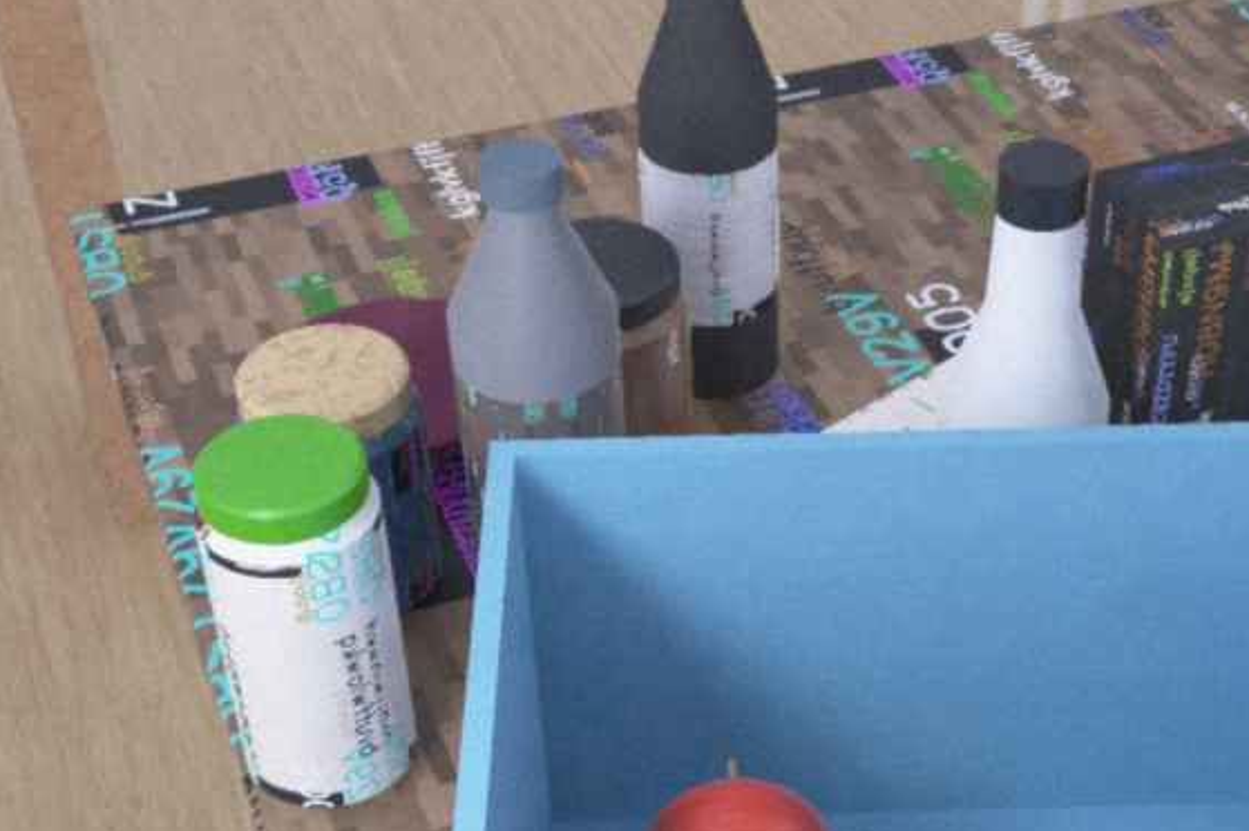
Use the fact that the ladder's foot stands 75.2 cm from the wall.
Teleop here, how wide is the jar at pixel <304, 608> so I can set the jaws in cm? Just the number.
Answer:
6.3
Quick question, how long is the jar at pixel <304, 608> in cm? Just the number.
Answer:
14.6
